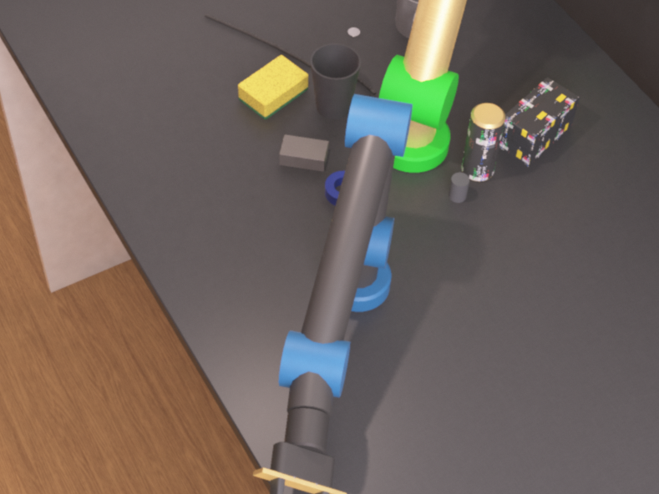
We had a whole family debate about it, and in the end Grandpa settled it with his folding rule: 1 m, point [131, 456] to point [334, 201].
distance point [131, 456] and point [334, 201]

1 m.

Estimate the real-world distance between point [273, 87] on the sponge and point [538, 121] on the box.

0.44 m.

